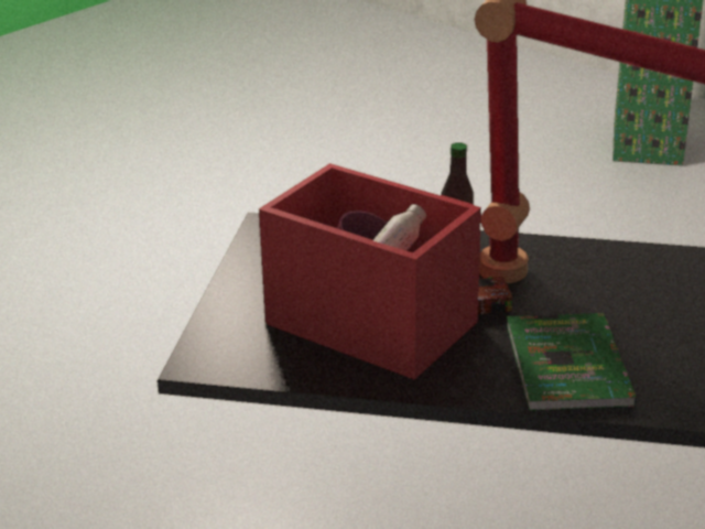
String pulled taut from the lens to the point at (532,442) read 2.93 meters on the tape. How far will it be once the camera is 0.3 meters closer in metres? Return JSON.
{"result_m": 2.63}
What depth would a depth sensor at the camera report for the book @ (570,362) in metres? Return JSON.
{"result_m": 2.08}
